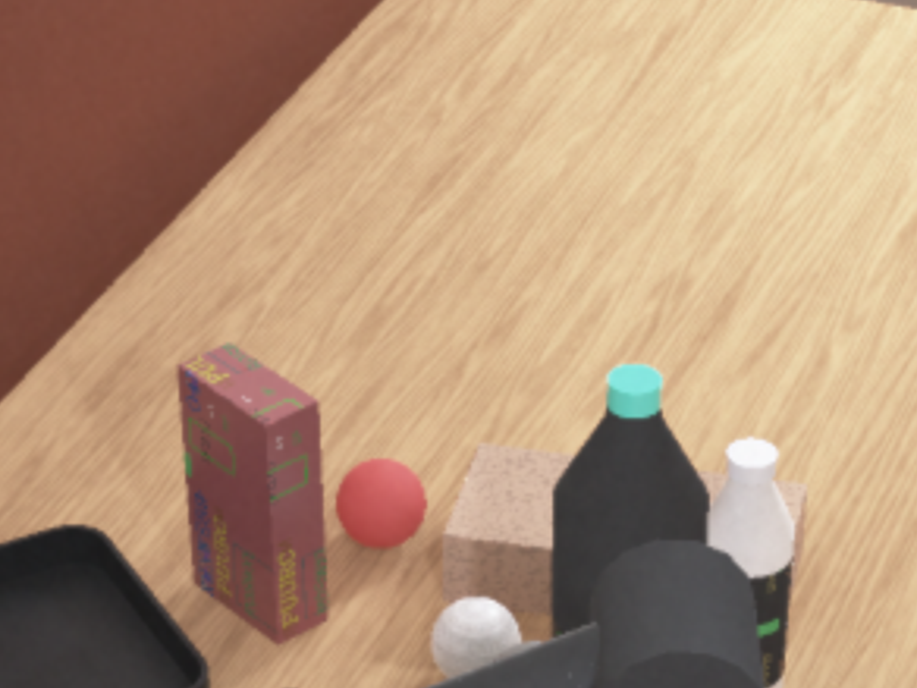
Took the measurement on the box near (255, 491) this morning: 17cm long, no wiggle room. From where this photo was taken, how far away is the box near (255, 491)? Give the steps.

Real span = 17.0 cm, as given
Edges: (245, 352), (267, 637)
Span in the image = sqrt((267 - 245)^2 + (637 - 352)^2) = 286 px
Focal length: about 3110 px
Depth = focal length * real span / span in the image = 3110 * 17.0 / 286 = 184.9 cm
